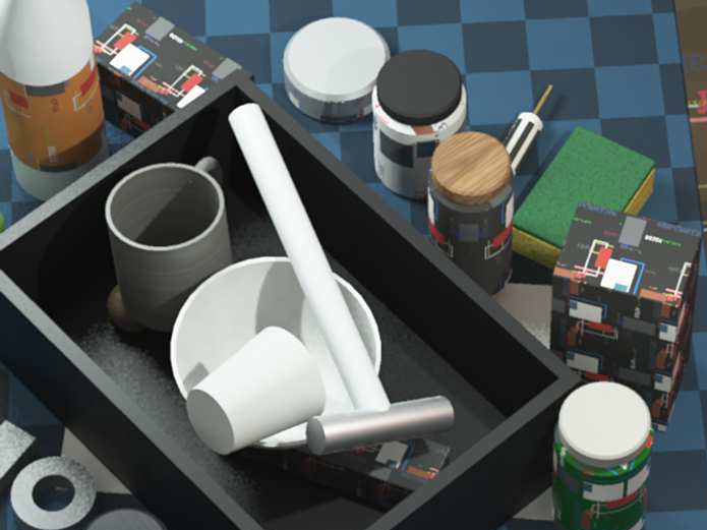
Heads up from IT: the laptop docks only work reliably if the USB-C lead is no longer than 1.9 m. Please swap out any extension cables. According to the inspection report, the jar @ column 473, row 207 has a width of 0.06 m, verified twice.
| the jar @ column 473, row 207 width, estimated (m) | 0.06 |
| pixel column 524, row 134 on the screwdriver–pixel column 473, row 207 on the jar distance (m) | 0.18 |
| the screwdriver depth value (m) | 2.52 |
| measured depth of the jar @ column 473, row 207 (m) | 2.36 |
